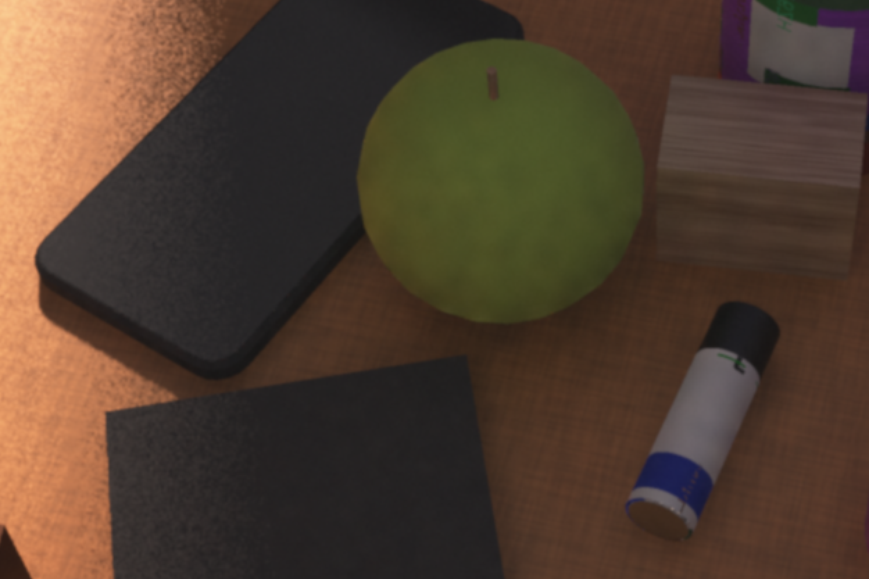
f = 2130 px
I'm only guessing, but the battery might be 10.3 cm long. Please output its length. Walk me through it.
Depth ≈ 54.9 cm
Endpoints: (651, 534), (757, 308)
Span in the image = sqrt((757 - 651)^2 + (534 - 308)^2) = 250 px
Physical span = depth * span in the image / focal length = 54.9 * 250 / 2130 = 6.4 cm
